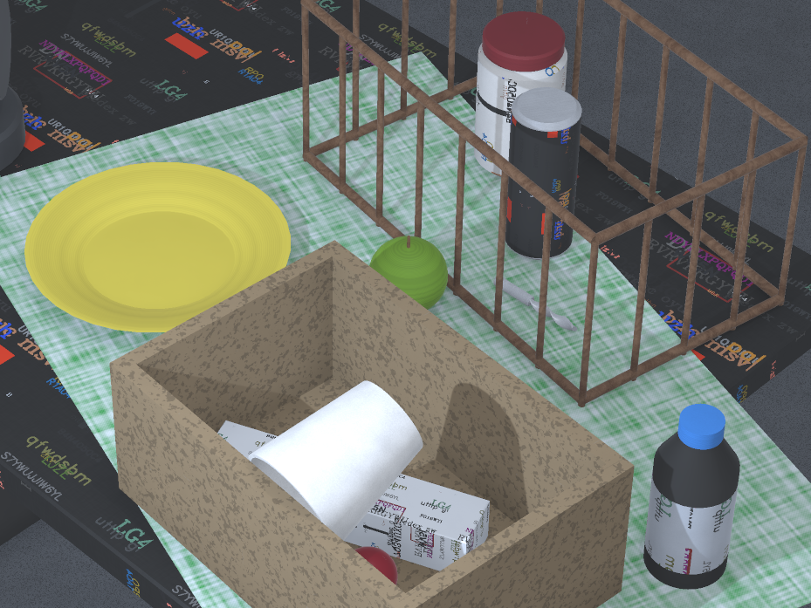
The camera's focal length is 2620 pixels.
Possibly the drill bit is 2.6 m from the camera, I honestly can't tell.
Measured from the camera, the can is 1.98 m away.
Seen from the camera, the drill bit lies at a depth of 2 m.
